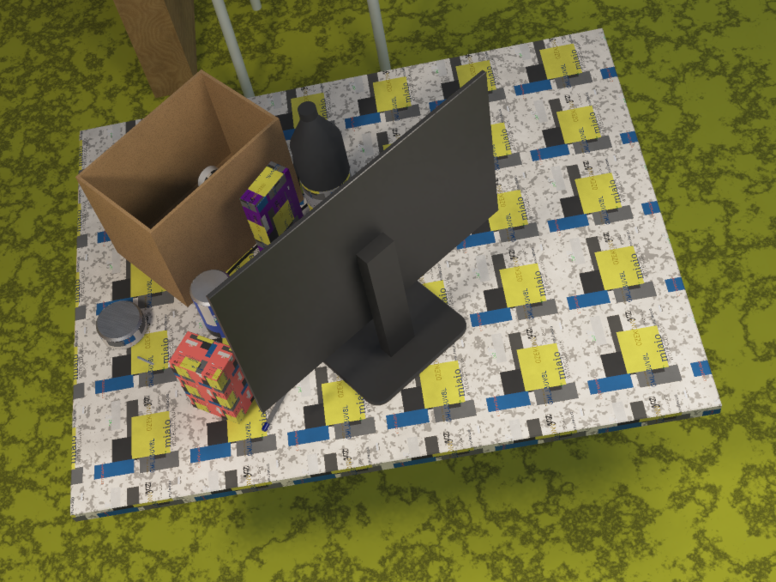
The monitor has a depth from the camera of 173 centimeters.
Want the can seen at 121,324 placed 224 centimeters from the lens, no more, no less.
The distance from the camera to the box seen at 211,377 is 183 centimeters.
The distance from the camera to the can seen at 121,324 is 205 centimeters.
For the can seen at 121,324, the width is 8 centimeters.
